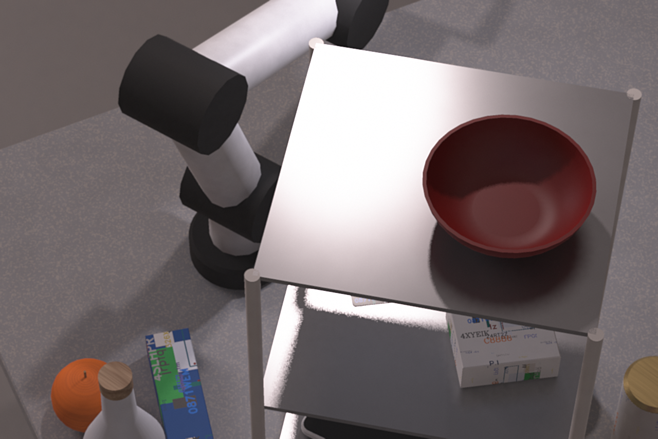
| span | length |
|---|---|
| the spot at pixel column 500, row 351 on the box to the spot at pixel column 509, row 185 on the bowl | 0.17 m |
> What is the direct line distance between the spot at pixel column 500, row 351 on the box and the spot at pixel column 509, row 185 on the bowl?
0.17 m.
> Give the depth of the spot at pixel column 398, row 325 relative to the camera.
1.9 m.
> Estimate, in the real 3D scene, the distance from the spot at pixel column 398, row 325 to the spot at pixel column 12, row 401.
1.39 m.
